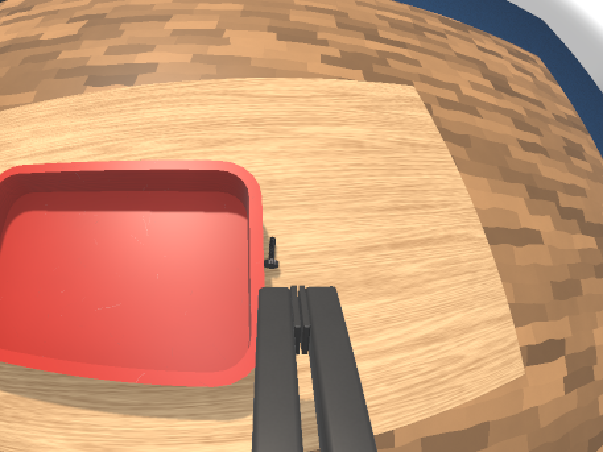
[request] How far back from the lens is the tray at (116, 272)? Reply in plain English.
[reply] Depth: 0.182 m.
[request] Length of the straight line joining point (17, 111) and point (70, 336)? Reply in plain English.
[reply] About 0.233 m, straight-line.
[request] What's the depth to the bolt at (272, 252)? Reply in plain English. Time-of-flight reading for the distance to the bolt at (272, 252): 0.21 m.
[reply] It's 0.21 m.
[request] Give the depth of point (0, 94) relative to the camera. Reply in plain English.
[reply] It's 0.237 m away.
